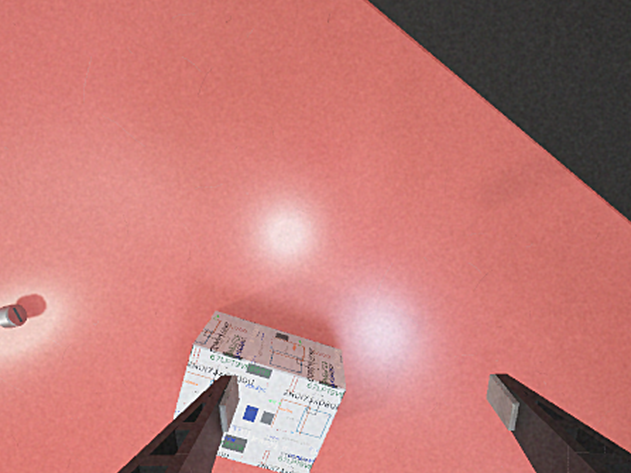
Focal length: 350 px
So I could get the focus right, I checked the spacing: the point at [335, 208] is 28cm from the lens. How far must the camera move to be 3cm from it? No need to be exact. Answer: 25cm
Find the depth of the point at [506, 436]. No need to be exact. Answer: approx. 32cm
